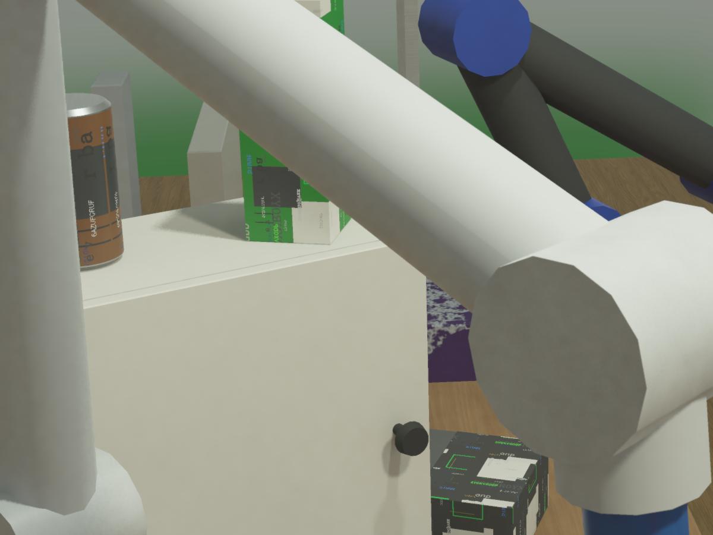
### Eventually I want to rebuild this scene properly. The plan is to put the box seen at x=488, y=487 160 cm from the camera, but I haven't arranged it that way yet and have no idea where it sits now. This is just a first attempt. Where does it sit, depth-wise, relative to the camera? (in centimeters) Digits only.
132.3

